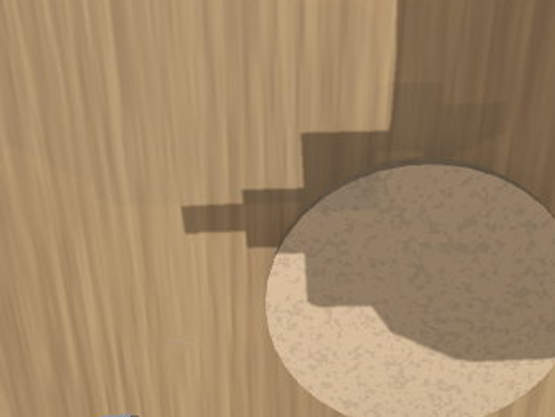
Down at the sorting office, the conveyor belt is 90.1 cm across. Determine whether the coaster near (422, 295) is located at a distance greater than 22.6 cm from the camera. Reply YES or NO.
NO
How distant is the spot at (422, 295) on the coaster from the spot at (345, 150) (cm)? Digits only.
4.8
